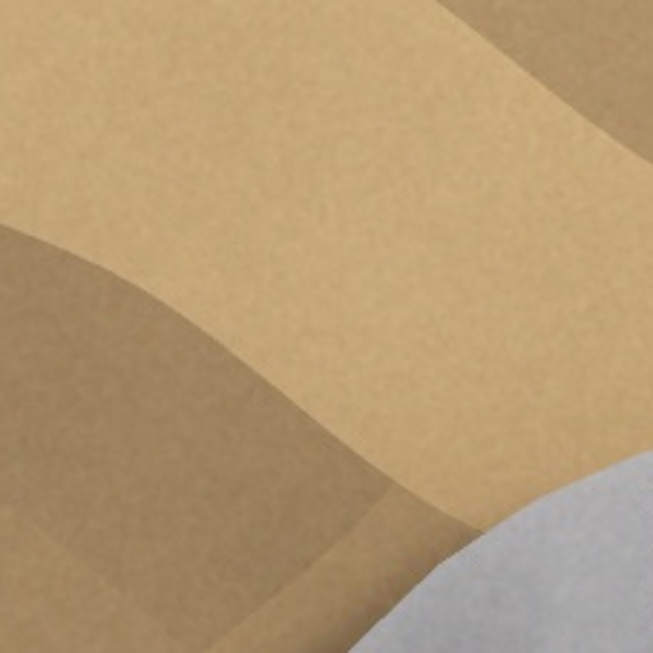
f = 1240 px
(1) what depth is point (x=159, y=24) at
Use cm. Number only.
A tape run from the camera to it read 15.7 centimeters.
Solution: 15.7
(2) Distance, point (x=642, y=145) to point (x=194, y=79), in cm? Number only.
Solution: 5.7
